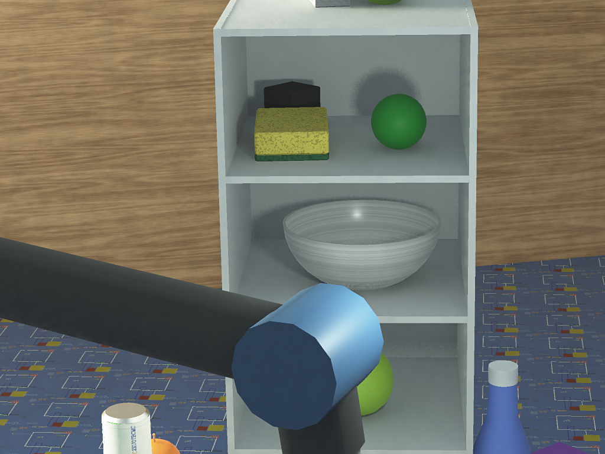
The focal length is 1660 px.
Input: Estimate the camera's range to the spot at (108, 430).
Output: 1823 mm
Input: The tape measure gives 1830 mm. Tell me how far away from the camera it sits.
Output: 1830 mm
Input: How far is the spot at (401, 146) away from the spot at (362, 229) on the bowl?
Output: 158 mm
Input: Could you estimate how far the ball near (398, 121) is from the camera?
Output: 1671 mm
